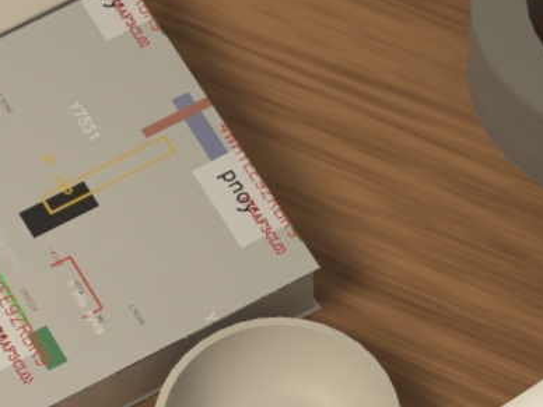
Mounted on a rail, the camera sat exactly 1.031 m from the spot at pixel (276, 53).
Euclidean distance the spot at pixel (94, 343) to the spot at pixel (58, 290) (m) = 0.022
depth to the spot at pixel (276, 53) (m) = 1.031
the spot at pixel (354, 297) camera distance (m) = 0.985
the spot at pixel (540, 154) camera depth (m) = 0.989
